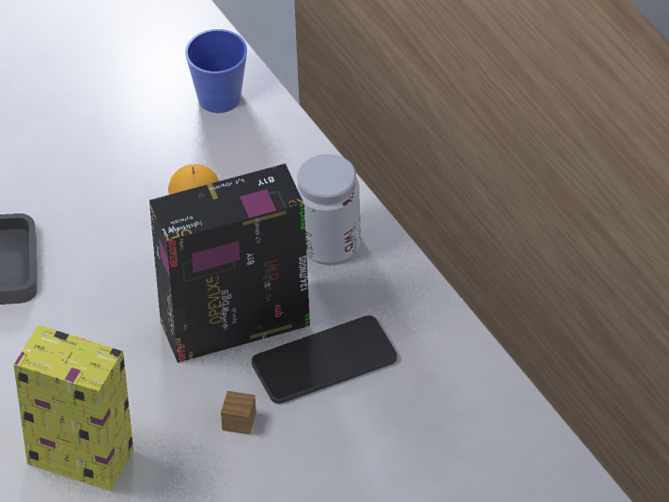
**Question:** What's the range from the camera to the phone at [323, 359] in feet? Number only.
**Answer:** 13.8

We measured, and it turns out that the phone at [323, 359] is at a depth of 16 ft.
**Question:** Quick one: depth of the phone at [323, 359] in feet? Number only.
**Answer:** 16

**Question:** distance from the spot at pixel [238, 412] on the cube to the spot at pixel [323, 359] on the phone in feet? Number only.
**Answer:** 0.5

